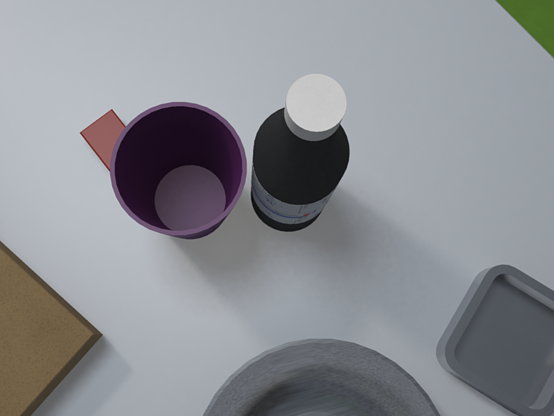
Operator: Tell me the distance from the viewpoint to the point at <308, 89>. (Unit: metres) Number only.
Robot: 0.369
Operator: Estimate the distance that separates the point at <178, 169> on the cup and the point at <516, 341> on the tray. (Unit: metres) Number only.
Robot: 0.295
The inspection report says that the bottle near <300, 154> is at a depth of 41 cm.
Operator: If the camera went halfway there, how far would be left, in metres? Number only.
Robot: 0.205
